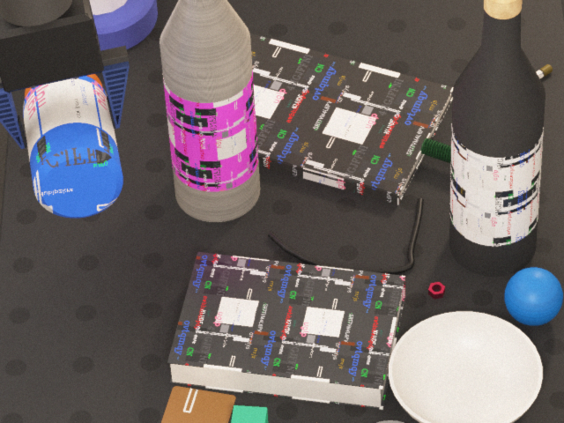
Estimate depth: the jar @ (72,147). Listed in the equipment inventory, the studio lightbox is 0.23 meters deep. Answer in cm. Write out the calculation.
Actual size ≈ 7.0 cm
Endpoints: (29, 156), (116, 140)
Size in the image = √((116 − 29)² + (156 − 140)²) = 88 px
Focal length ≈ 2430 px
Depth = focal length × actual size ÷ size in the image = 2430 × 7.0 ÷ 88 = 193.3 cm
